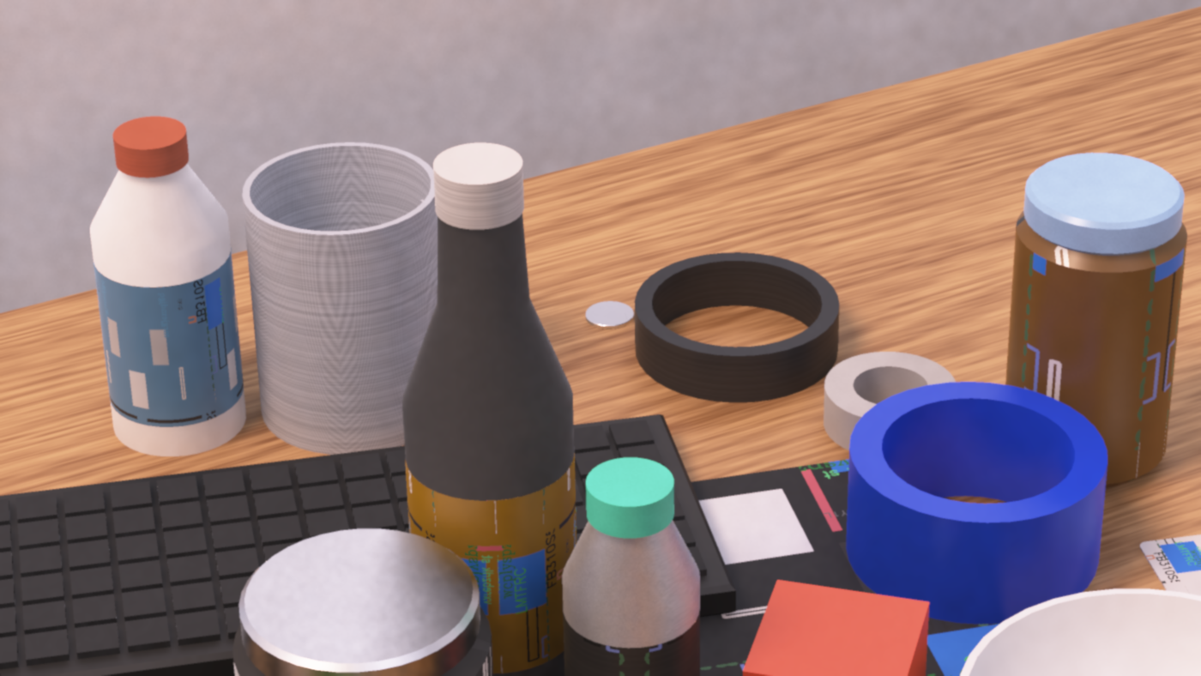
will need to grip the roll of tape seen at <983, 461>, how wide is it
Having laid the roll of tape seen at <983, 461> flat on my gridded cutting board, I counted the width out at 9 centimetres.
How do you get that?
Real size = 9.0 cm (given)
Answer: 9.0 cm
